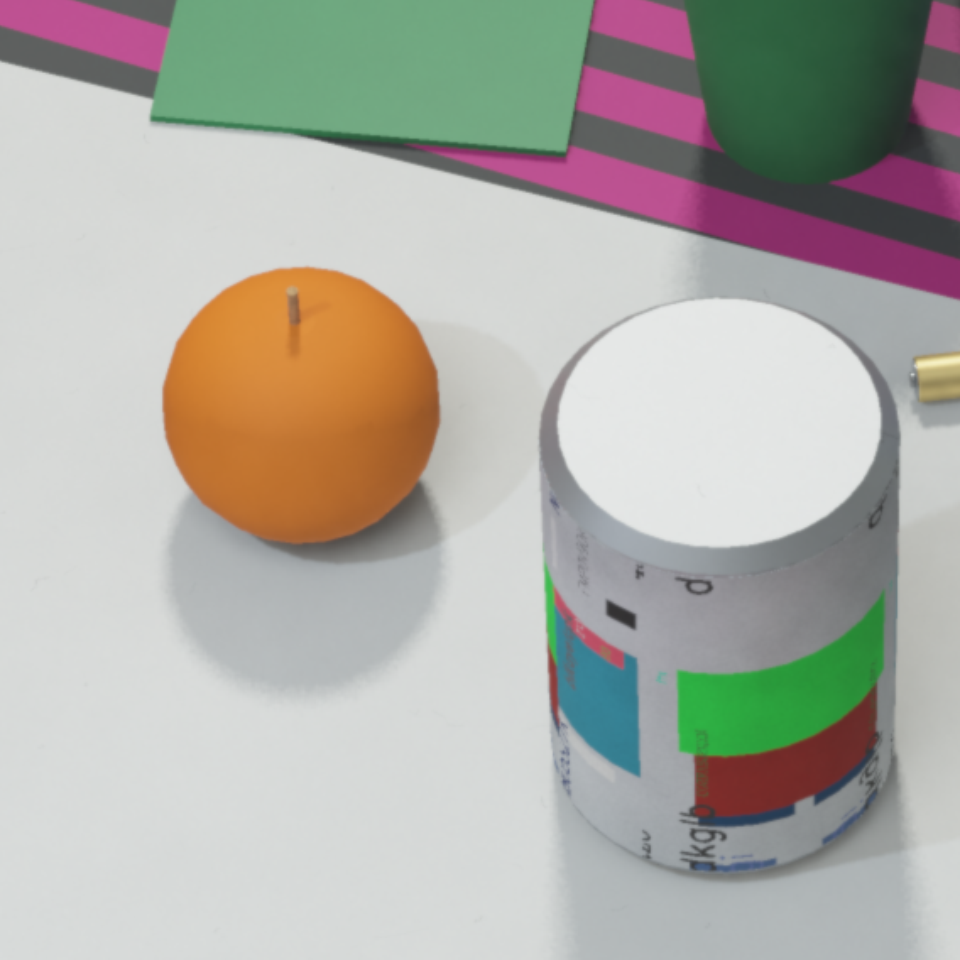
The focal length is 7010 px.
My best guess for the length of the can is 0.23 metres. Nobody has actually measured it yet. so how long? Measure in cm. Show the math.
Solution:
Depth ~ 146.6 cm
Edge pixels: (720, 298), (720, 872)
Size in the image = 872 - 298 = 574 px
Physical size = depth * size in the image / focal length = 146.6 * 574 / 7010 = 12.0 cm
